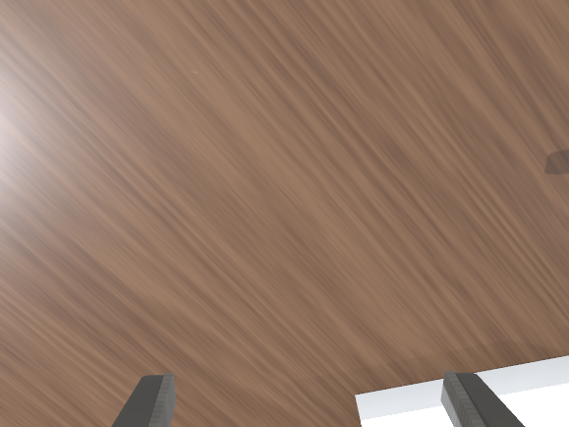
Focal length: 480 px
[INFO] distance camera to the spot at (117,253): 241 mm.
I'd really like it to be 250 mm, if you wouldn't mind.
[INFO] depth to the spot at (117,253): 241 mm.
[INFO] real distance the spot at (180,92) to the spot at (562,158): 179 mm.
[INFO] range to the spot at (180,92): 215 mm.
